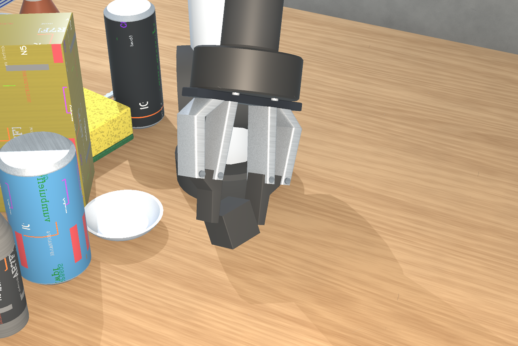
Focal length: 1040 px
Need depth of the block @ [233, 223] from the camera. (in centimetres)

Approximately 69.9cm

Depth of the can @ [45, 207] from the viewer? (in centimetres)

Approximately 85.7cm

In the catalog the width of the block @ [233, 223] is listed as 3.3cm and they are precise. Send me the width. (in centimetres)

3.3cm

